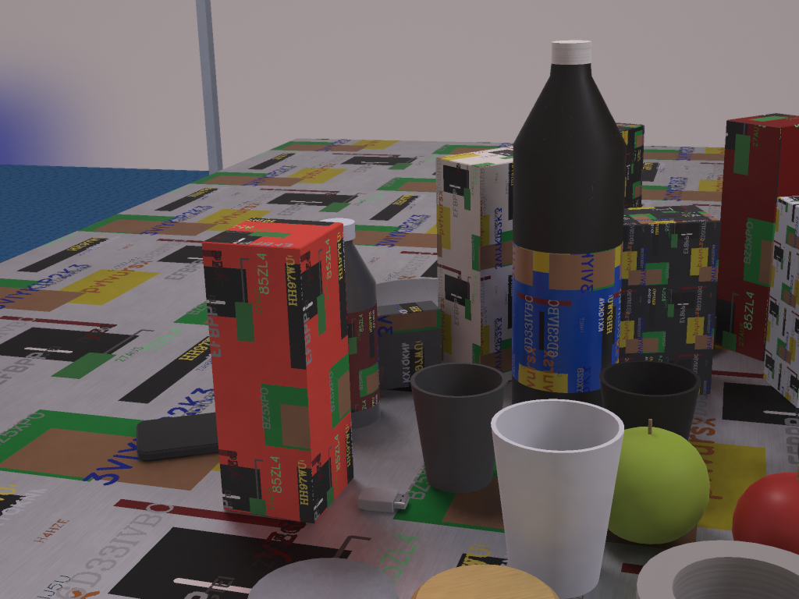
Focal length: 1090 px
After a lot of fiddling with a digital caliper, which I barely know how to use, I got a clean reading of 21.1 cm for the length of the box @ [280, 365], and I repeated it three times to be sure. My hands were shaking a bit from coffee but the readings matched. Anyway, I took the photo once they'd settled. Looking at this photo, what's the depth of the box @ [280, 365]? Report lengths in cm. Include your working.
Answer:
Physical size ~ 21.1 cm (as stated)
Endpoints: (272, 218), (284, 517)
Size in the image = sqrt((284 - 272)**2 + (517 - 218)**2) = 299 px
Distance from the camera = focal length * physical size / size in the image = 1090 * 21.1 / 299 = 76.9 cm
